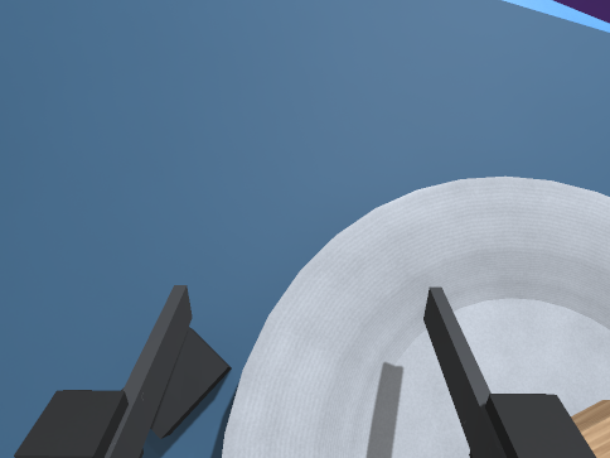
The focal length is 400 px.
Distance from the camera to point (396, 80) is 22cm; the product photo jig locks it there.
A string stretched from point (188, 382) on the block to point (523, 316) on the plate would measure 14cm.
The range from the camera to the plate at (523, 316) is 17.2cm.
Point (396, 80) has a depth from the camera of 22cm.
